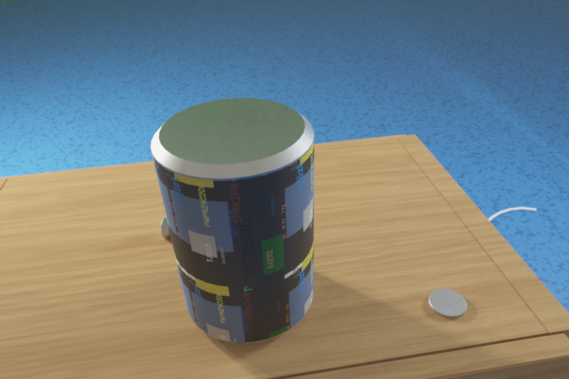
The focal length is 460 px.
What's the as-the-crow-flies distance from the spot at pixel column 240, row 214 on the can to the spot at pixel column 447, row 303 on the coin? about 13.9 centimetres
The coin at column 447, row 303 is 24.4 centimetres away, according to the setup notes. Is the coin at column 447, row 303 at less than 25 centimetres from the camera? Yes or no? yes
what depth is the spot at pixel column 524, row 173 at about 80.9 centimetres
